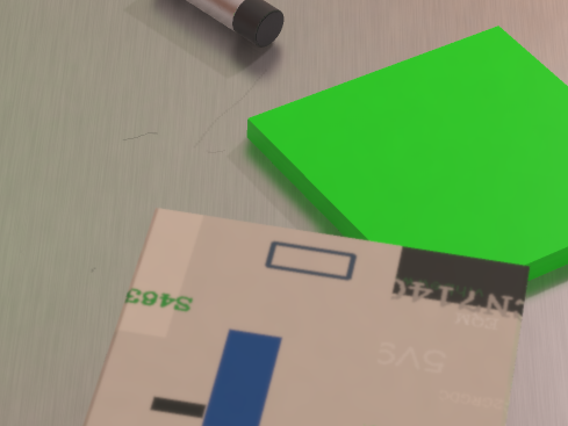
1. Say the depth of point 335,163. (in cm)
Approx. 82 centimeters.
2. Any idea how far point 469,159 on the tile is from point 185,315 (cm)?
Approx. 36.3 centimeters.
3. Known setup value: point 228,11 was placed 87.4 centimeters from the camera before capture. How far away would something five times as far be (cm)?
437 centimeters.
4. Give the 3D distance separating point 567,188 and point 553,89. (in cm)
Approx. 5 centimeters.
